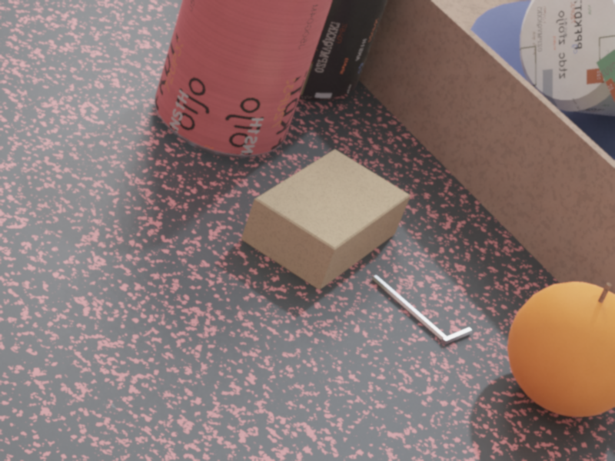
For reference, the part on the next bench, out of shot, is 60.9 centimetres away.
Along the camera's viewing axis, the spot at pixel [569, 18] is 96 centimetres out.
